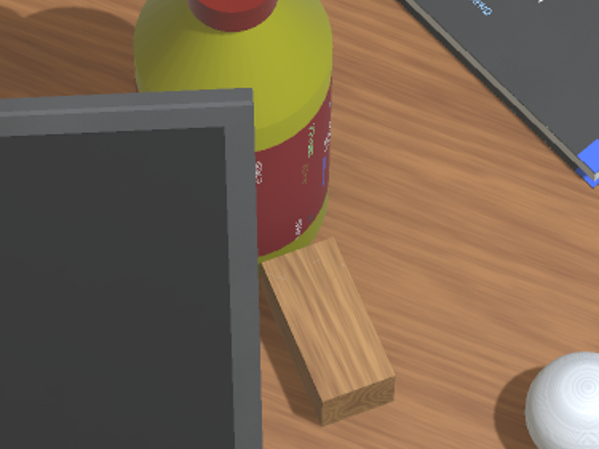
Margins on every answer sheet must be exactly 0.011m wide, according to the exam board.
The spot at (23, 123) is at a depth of 1.4m.
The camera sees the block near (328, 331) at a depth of 1.5m.
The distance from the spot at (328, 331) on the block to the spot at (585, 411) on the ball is 0.1m.
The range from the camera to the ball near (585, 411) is 1.5m.
